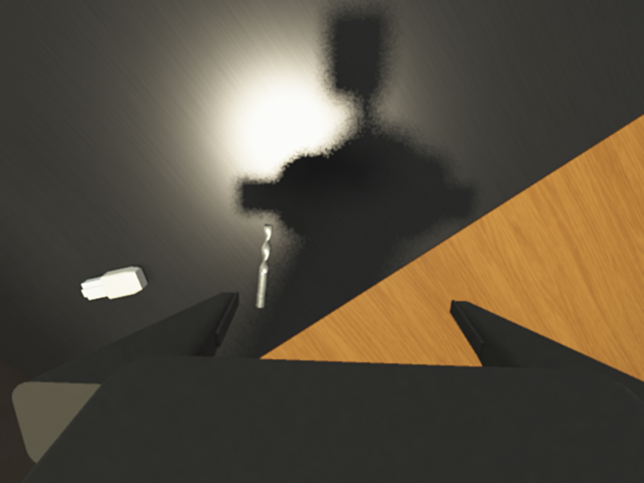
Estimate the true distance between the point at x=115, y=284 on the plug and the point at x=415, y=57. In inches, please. 9.1
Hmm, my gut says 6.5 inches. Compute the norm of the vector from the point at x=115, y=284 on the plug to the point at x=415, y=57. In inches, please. 9.1
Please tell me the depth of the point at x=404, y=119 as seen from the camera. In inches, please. 8.8
